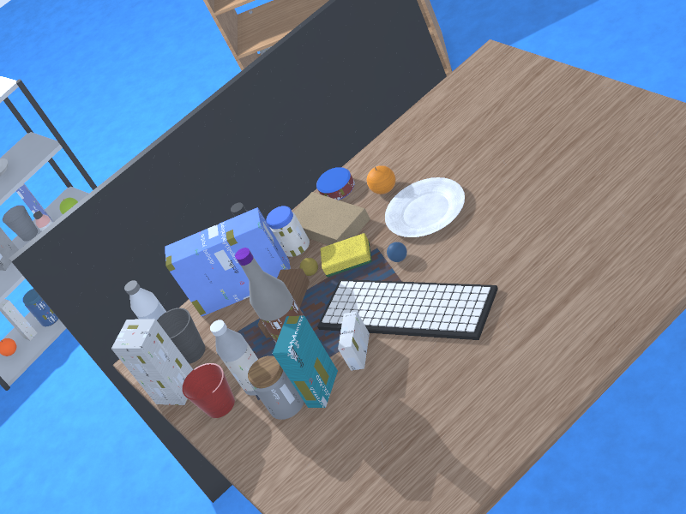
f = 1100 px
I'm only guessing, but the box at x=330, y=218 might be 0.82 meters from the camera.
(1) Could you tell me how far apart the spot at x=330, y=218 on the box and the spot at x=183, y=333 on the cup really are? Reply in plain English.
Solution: Estimated: 0.43 meters.
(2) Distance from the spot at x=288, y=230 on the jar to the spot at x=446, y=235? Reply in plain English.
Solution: I get 0.35 meters.
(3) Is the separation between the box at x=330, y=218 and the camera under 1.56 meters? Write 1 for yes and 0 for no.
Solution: 0
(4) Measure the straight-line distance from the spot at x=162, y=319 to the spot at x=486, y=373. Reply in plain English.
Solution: Looks like 0.72 meters.
